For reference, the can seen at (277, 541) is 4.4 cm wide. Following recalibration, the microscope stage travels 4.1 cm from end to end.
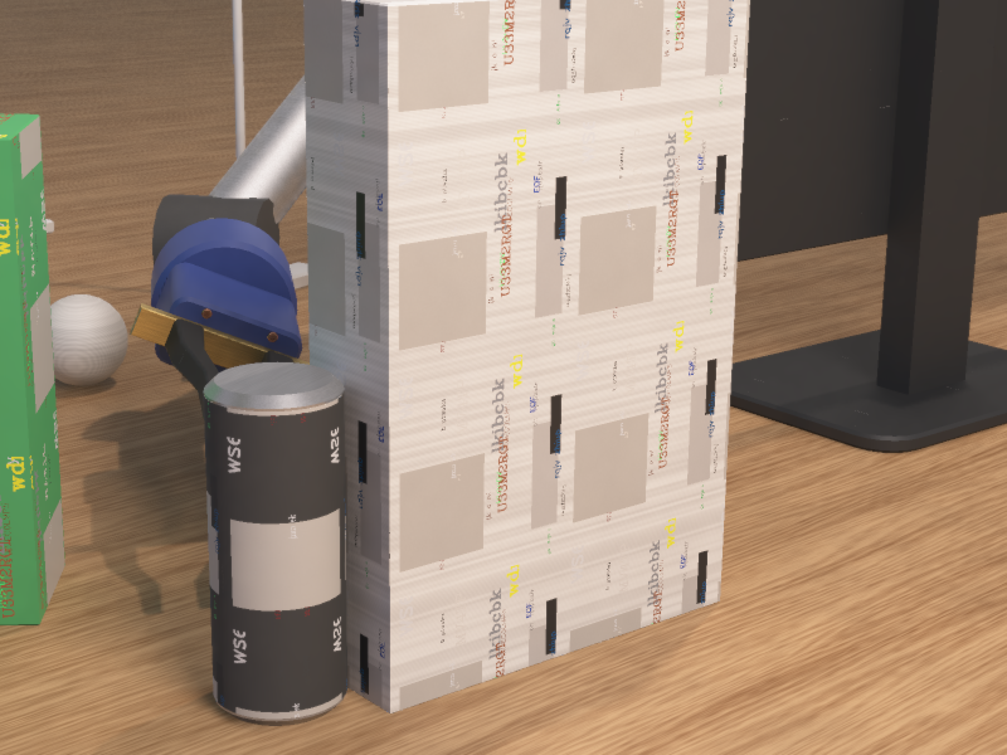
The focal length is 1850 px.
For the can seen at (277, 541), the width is 4.4 cm.
